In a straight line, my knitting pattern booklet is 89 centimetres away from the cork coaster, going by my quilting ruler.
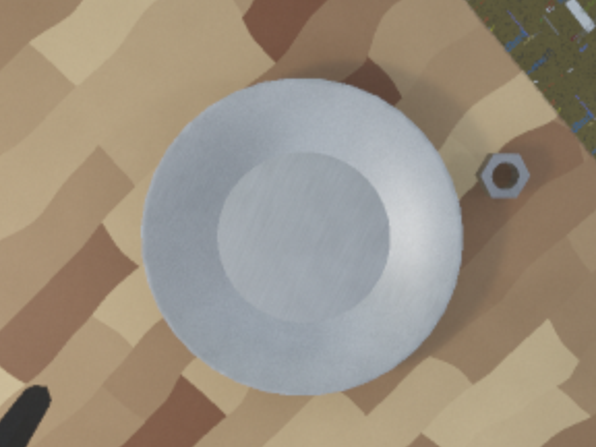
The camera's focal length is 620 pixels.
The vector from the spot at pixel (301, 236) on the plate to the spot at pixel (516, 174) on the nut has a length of 13.4 centimetres.
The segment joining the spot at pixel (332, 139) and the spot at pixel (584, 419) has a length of 24.7 centimetres.
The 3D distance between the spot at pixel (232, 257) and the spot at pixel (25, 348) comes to 13.9 centimetres.
